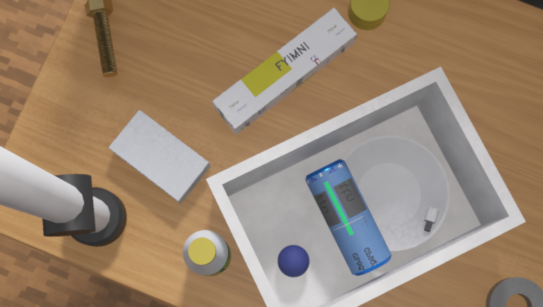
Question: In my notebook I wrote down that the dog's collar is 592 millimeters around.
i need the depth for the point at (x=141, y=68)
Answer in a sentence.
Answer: The camera is separated from the point at (x=141, y=68) by 1000 millimeters.

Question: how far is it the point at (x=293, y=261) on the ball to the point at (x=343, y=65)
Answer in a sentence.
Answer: A string stretched from the point at (x=293, y=261) on the ball to the point at (x=343, y=65) would measure 270 millimeters.

